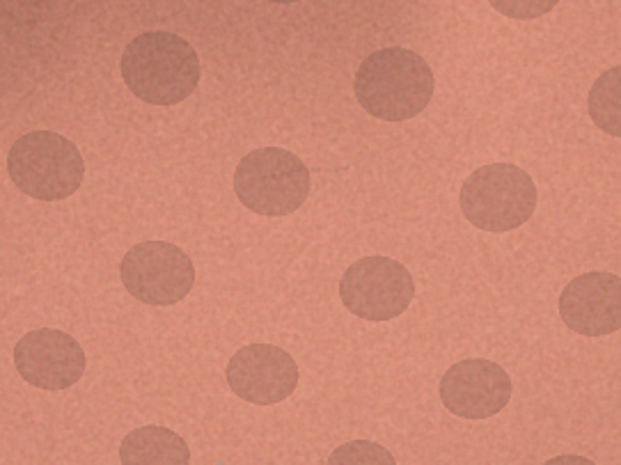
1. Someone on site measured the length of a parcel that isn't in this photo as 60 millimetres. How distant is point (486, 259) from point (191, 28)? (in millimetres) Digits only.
58
